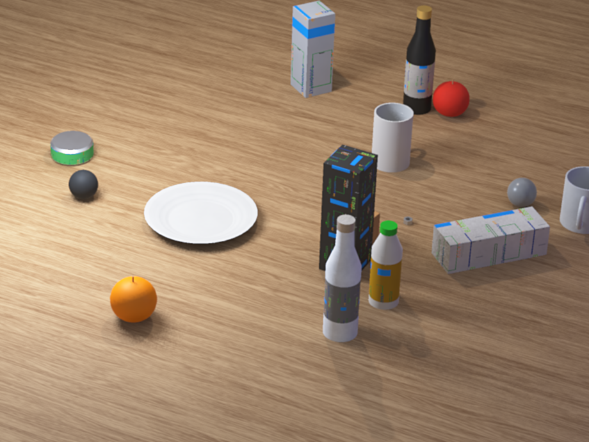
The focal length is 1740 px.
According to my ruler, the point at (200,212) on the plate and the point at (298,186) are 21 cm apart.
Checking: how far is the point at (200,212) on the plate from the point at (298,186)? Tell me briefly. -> 21 cm
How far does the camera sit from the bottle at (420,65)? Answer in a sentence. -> It's 350 cm away.
